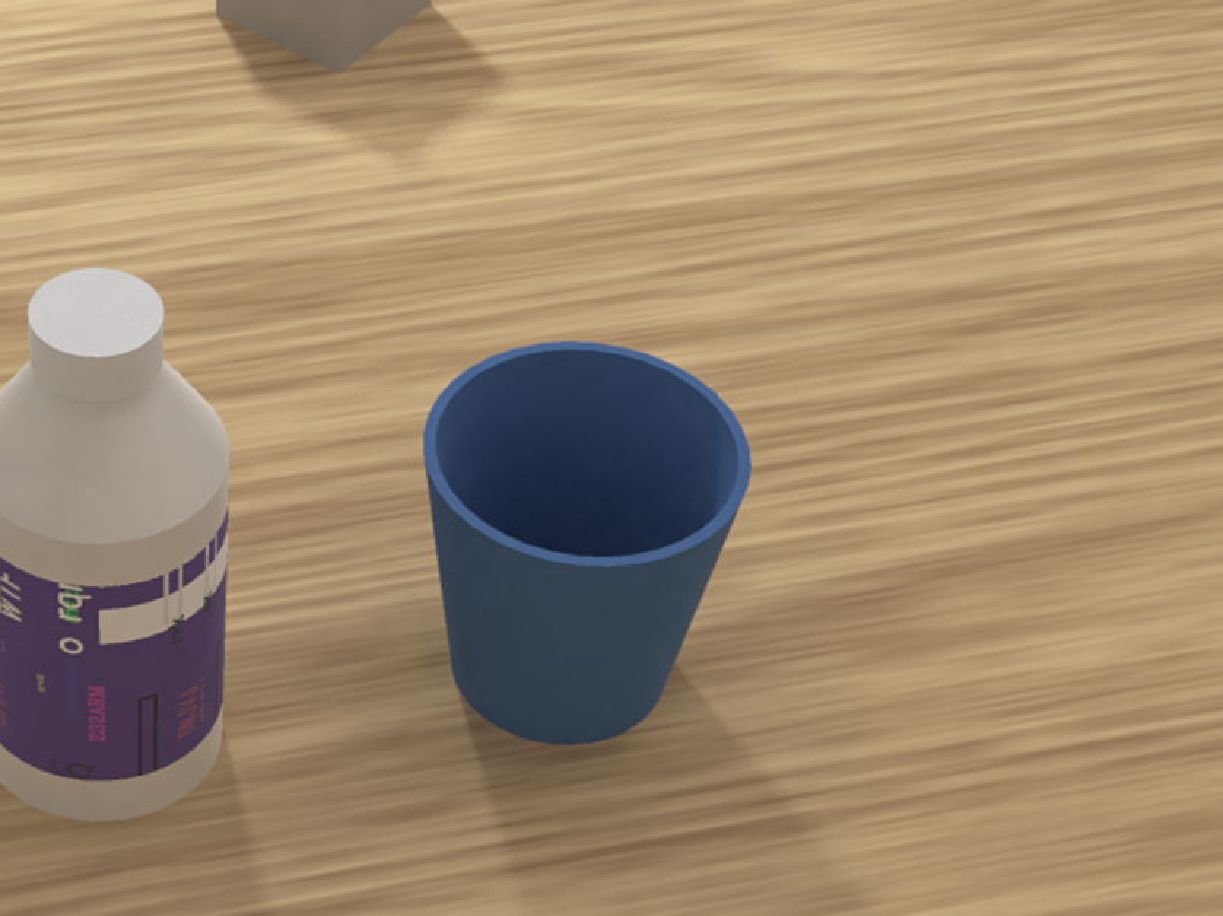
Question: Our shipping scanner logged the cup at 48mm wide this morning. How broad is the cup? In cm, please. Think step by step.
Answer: True size ≈ 4.8 cm (given)
No estimate is needed, so the answer is 4.8 cm.
